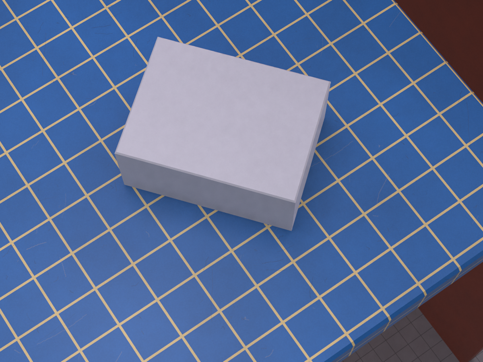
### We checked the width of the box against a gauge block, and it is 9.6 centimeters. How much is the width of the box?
9.6 centimeters.

